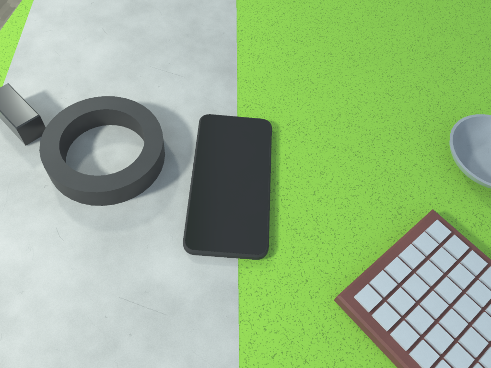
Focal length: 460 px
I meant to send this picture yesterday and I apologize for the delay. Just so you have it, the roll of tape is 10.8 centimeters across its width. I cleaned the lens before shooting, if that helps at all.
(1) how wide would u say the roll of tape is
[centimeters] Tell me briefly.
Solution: 10.8 centimeters
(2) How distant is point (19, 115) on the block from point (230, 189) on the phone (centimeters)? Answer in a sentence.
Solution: I get 20.6 centimeters.
